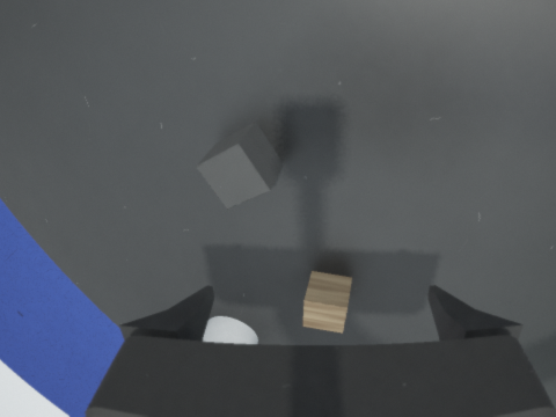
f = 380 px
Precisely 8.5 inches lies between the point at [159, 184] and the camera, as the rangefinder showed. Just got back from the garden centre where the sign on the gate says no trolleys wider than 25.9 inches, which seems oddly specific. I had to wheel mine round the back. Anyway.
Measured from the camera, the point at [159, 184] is 8.5 inches away.
